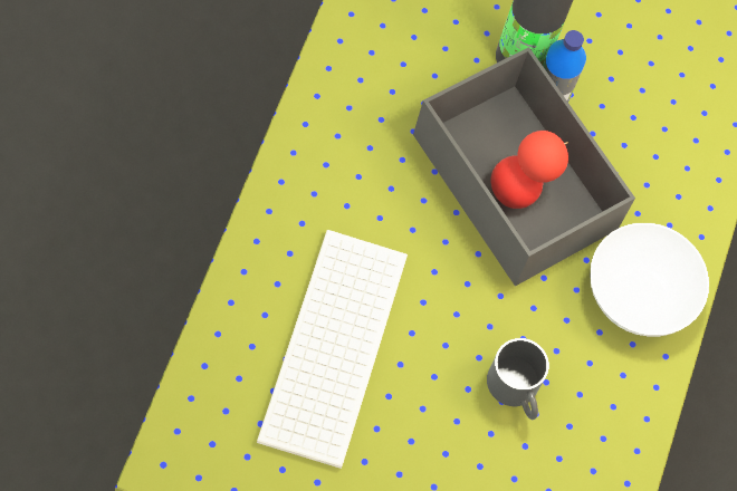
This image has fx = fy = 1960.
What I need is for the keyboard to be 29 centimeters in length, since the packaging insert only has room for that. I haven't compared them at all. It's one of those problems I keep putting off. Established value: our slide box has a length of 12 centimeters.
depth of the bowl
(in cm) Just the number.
310

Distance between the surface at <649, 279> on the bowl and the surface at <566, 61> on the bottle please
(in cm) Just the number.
37

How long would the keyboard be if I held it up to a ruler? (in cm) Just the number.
35

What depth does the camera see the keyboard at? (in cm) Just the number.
296

